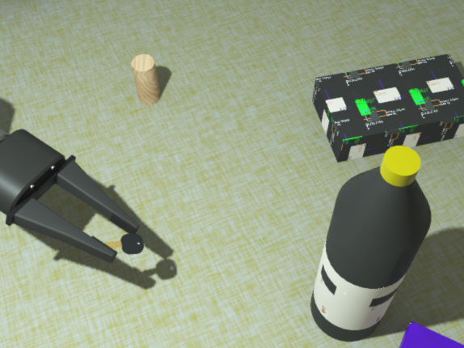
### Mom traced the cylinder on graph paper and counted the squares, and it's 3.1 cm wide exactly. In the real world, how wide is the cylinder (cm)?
3.1 cm

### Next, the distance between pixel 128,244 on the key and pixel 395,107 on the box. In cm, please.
42.6 cm

